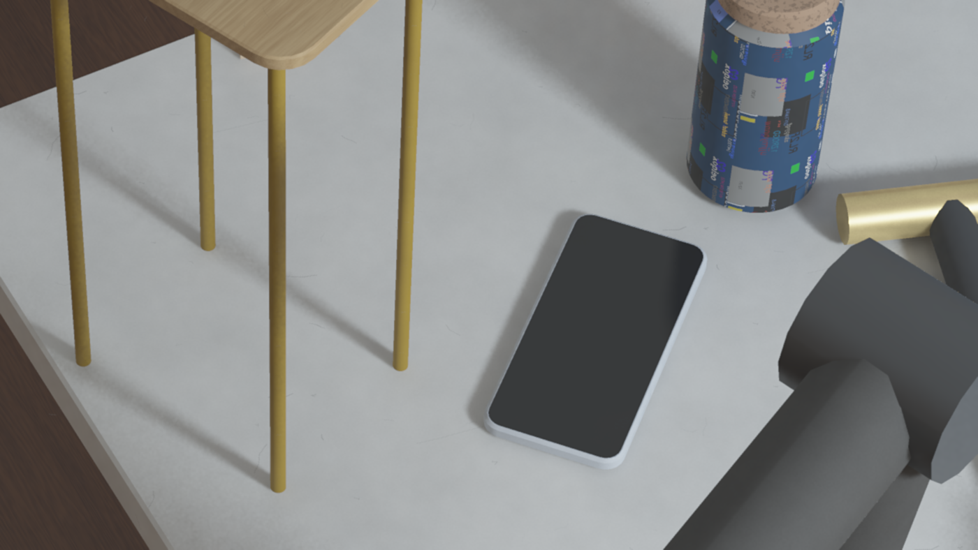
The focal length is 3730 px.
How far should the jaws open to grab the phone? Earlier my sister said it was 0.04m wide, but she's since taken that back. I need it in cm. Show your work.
Distance ~ 185.7 cm
Endpoints: (530, 312), (662, 369)
Span in pixels = sqrt((662 - 530)**2 + (369 - 312)**2) = 144 px
Actual span = distance * span in pixels / focal length = 185.7 * 144 / 3730 = 7.2 cm
